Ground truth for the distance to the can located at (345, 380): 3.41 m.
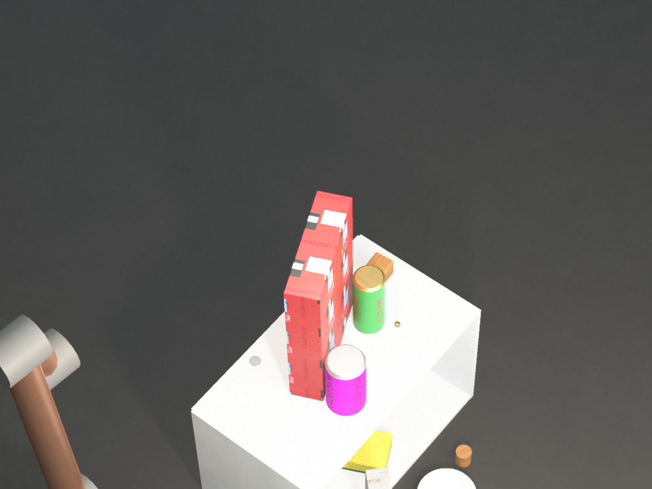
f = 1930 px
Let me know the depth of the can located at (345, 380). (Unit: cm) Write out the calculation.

Depth = 341.0 cm (your figure)
No estimate is needed, so the answer is 341.0 cm.
